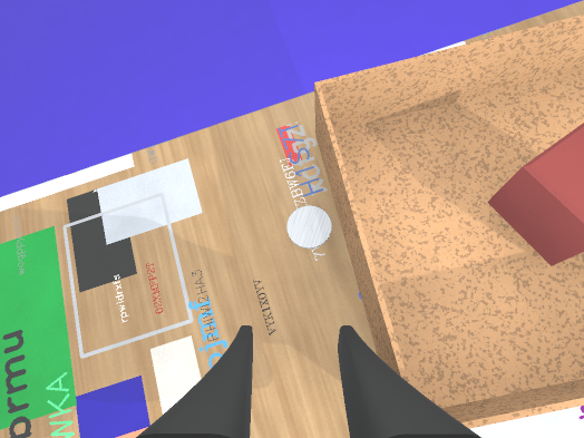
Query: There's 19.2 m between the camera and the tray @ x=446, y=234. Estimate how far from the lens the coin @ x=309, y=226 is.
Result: ~19.9 centimetres
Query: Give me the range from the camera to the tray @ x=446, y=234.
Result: Roughly 19.2 centimetres. The 19.2 m figure must have the wrong number or unit.
